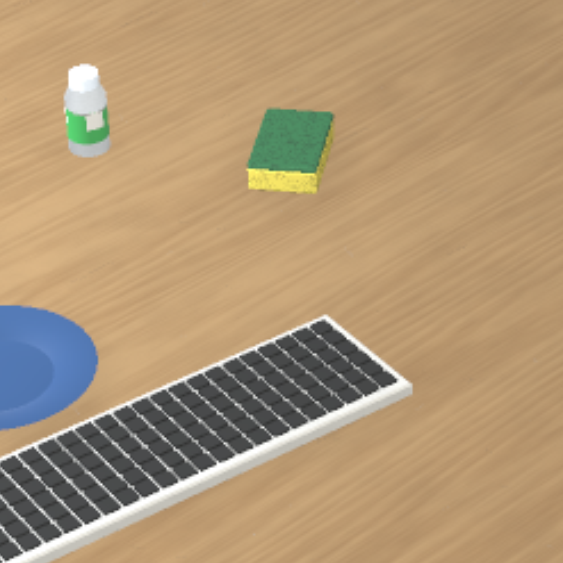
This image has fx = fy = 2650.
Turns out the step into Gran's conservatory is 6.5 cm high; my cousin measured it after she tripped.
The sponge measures 7 cm across.
